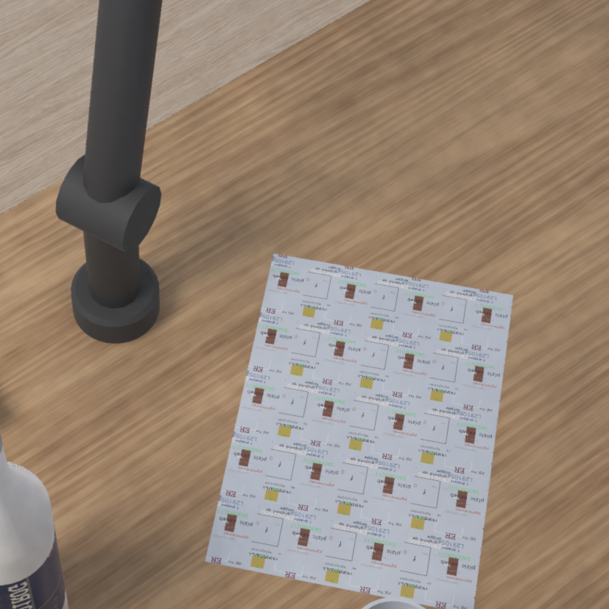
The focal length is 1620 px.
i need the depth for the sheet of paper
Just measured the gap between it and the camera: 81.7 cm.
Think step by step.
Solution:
Depth = 81.7 cm (as stated)
No estimate is needed, so the answer is 81.7 cm.
